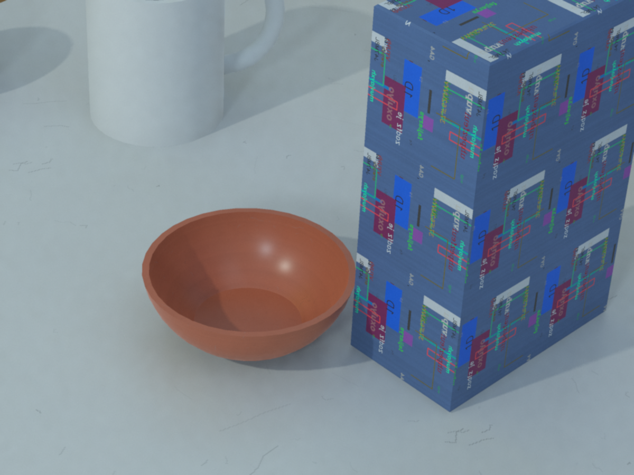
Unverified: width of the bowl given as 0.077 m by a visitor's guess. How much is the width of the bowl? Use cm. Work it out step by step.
Depth ≈ 73.7 cm
Opposite edges: (144, 284), (354, 284)
Size in pixels = 354 - 144 = 210 px
Focal length ≈ 1750 px
Physical size = depth · size in pixels / focal length = 73.7 · 210 / 1750 = 8.8 cm
